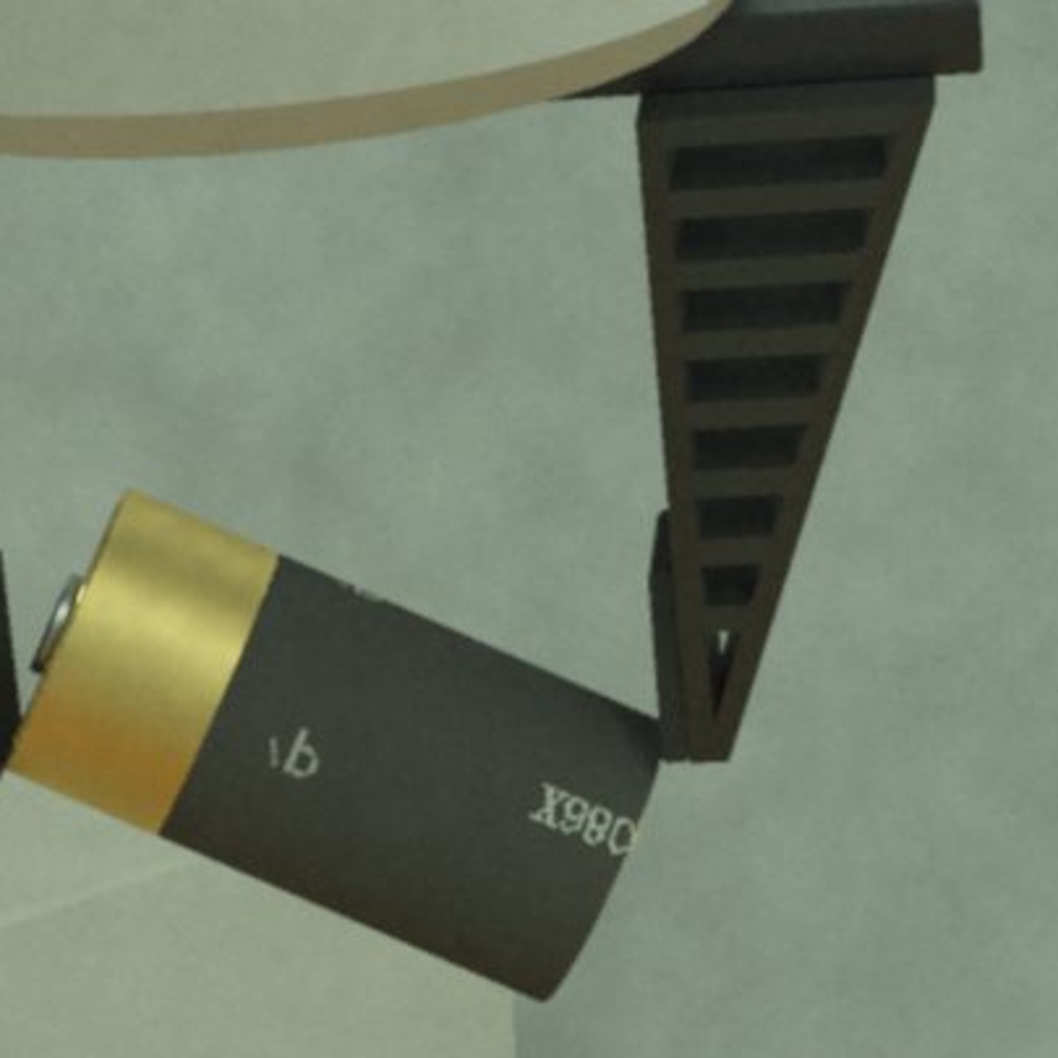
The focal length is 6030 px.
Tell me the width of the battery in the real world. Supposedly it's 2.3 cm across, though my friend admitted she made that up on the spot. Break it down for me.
Depth ≈ 50.2 cm
Opposite edges: (274, 884), (396, 604)
Size in pixels = sqrt((396 - 274)^2 + (884 - 604)^2) = 305 px
Actual size = depth * size in pixels / focal length = 50.2 * 305 / 6030 = 2.5 cm
